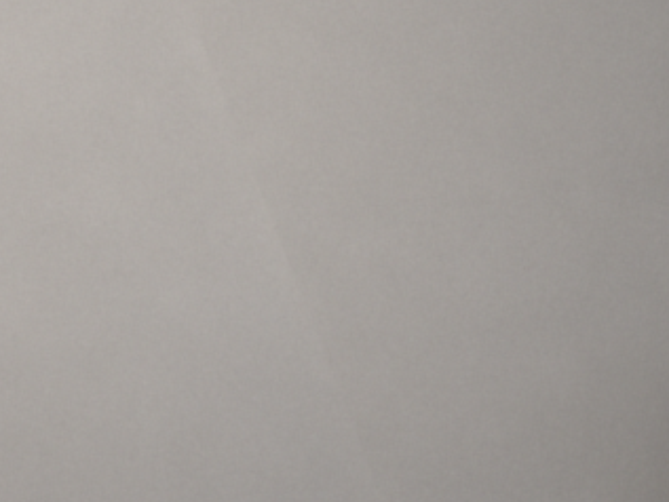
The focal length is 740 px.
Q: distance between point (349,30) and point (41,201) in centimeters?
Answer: 11.9 cm
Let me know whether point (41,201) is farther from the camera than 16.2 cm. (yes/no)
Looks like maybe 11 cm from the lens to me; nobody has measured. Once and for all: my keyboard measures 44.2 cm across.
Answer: Yes
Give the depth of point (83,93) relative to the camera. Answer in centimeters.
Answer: 24.7 cm
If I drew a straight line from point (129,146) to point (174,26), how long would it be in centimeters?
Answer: 4.2 cm
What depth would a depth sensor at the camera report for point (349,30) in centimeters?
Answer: 23.8 cm
